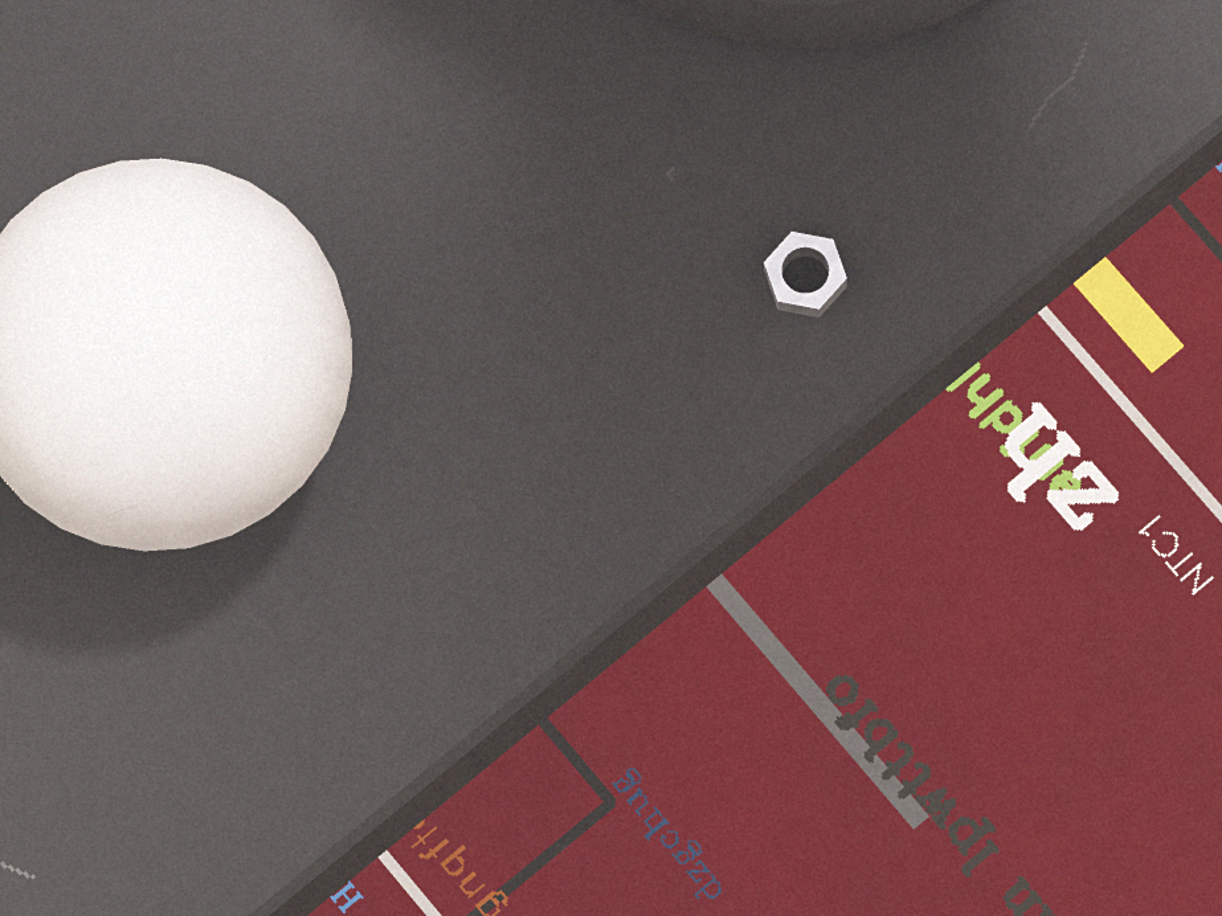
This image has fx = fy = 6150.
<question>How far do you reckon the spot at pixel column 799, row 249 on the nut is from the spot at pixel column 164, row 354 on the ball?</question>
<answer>125 mm.</answer>
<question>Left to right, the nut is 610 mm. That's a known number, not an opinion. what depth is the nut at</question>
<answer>1079 mm.</answer>
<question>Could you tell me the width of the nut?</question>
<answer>610 mm can't be right. It looks like about 13 mm.</answer>
